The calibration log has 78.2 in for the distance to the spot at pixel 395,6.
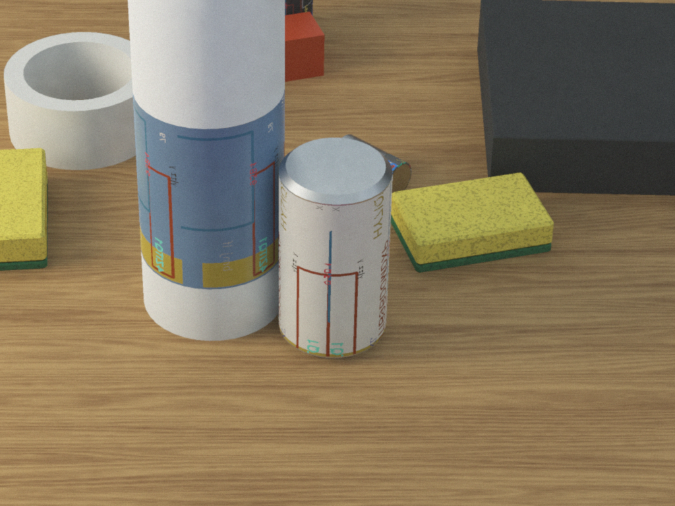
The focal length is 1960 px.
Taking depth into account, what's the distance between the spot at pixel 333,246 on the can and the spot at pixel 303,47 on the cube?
Straight line: 16.8 in.
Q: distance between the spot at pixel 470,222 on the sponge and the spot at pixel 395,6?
I get 16.3 in.
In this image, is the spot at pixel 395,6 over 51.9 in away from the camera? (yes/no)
yes
